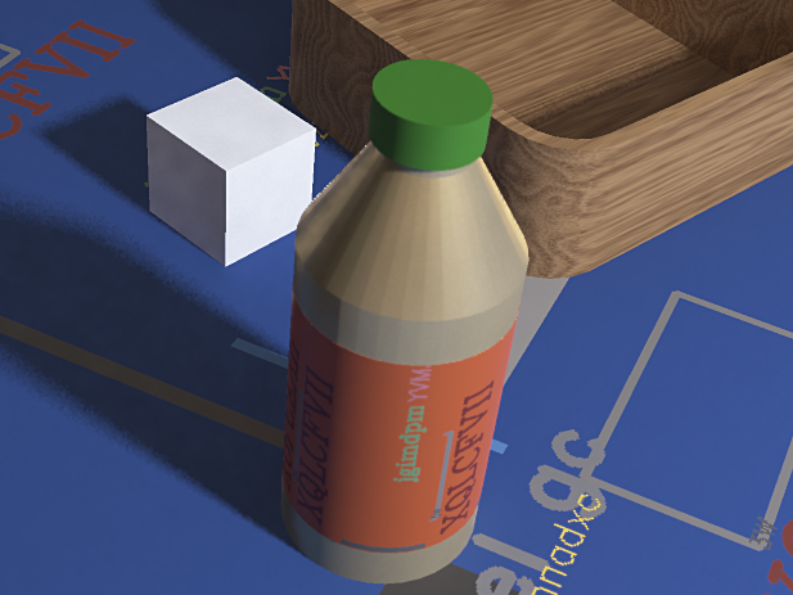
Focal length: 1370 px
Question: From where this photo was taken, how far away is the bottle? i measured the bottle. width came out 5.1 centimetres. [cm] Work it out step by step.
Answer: Real size = 5.1 cm (from the question)
Endpoints: (290, 314), (515, 328)
Size in the image = sqrt((515 - 290)^2 + (328 - 314)^2) = 225 px
Distance = focal length * real size / size in the image = 1370 * 5.1 / 225 = 31.1 cm
